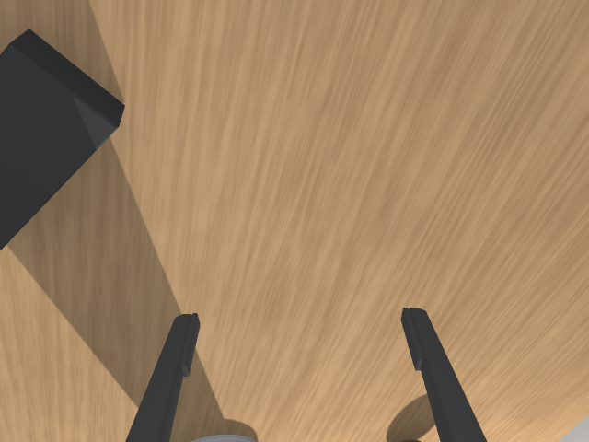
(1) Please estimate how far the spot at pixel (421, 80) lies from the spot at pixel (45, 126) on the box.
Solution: 165 millimetres.
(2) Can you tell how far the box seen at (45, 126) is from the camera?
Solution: 150 millimetres.
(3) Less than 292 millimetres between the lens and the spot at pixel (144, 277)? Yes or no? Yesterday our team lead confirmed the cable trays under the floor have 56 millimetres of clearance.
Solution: Yes.
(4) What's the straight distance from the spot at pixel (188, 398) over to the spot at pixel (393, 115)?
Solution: 254 millimetres.
